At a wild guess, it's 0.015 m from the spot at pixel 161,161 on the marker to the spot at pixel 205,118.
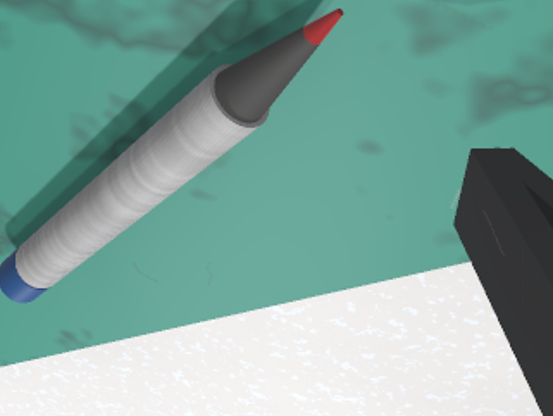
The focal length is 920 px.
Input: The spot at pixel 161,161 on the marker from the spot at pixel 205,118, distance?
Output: 0.016 m.
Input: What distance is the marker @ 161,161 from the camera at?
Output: 0.166 m.
